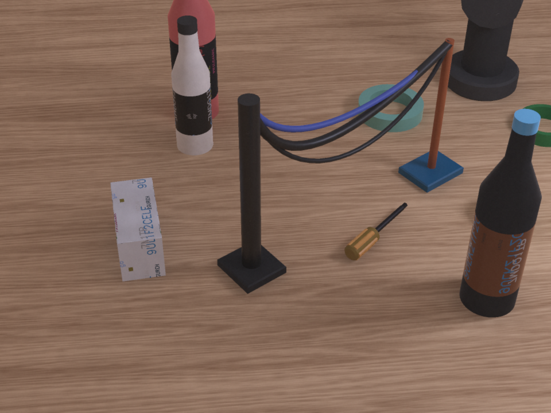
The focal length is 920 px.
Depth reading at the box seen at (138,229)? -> 1250 mm
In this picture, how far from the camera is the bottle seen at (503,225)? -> 1124 mm
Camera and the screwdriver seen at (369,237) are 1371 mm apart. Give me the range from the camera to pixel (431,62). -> 1355 mm
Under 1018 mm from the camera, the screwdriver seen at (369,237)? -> No
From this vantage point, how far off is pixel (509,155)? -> 1139 mm
